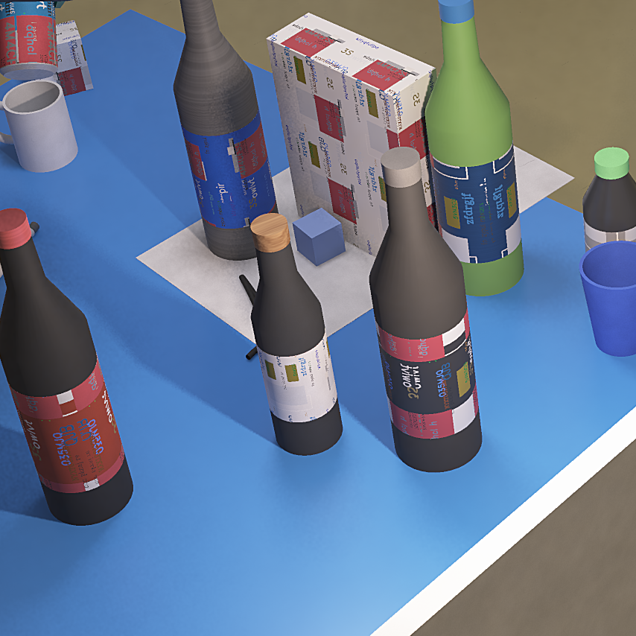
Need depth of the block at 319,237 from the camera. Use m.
1.83 metres
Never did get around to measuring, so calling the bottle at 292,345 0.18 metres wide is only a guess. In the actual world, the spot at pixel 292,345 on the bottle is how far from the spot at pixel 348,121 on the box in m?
0.28 metres
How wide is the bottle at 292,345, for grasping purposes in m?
0.06 metres
